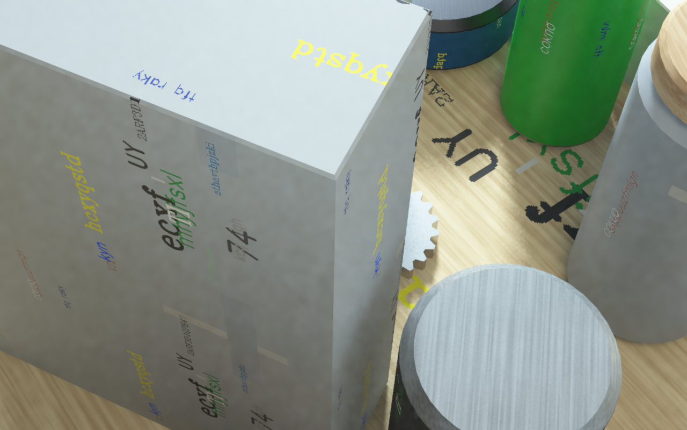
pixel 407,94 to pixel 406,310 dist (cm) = 20
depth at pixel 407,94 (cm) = 28
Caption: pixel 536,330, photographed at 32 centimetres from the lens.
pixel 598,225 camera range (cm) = 41
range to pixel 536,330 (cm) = 32
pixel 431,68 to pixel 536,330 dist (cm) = 23
